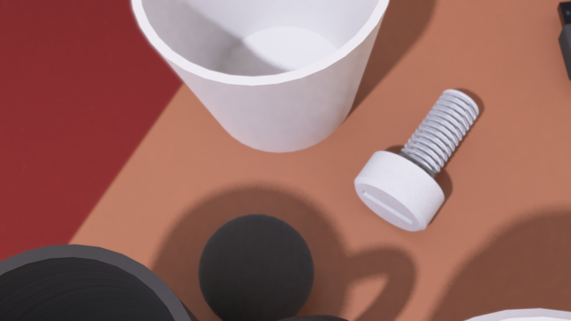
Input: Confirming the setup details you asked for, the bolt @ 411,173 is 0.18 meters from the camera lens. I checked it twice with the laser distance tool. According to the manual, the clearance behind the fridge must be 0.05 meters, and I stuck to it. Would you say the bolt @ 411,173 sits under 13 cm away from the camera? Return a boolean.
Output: False
